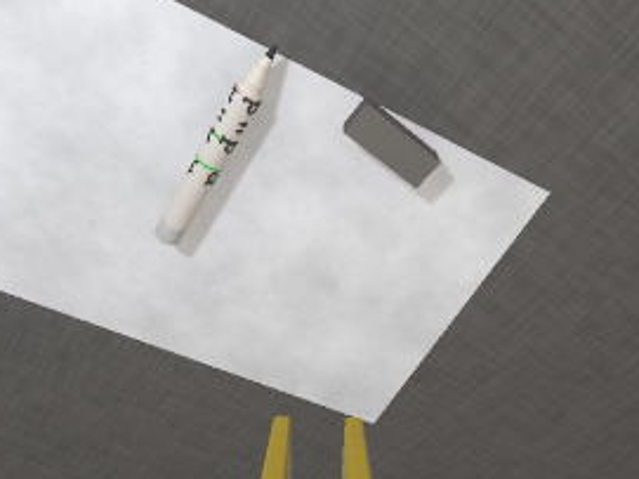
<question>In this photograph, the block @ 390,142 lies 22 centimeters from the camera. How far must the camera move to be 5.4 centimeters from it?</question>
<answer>16.6 centimeters.</answer>
